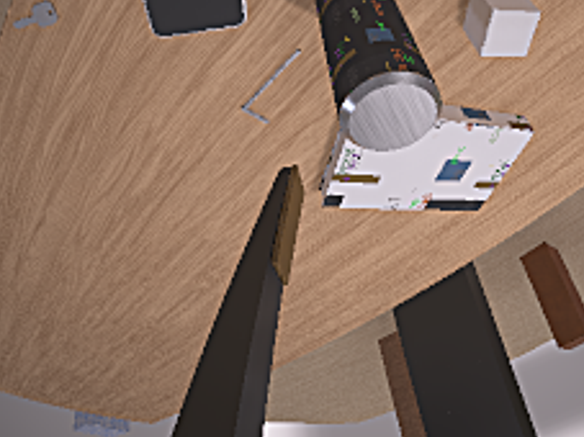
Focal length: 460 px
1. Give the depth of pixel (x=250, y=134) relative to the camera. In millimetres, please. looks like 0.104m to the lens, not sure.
399 mm.
